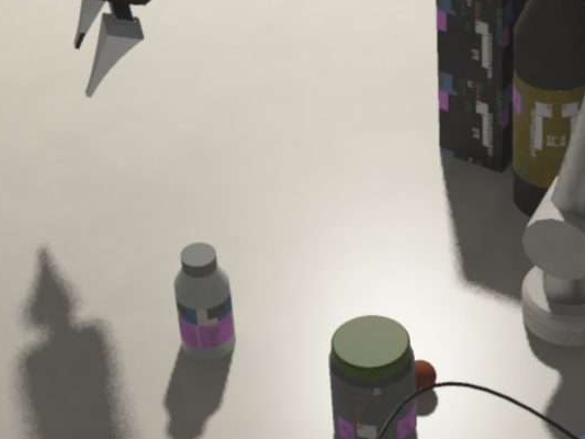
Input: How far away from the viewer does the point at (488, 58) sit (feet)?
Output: About 6.5 ft from the camera.
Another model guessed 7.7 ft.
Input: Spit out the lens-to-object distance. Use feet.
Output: Approximately 6.5 ft.
